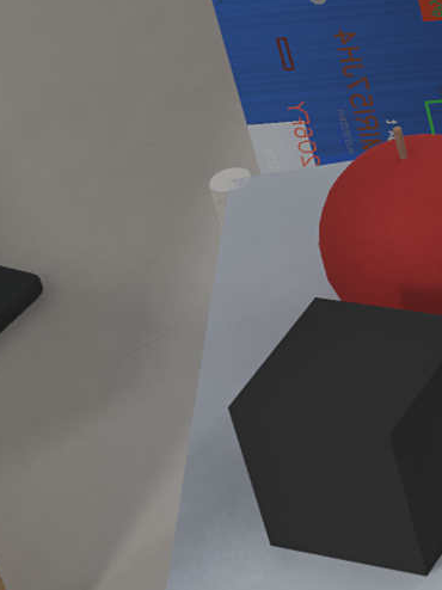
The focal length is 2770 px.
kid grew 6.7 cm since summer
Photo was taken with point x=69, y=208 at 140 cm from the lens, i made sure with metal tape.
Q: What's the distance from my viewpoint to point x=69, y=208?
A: 140 cm
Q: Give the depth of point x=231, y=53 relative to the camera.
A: Approx. 104.5 cm
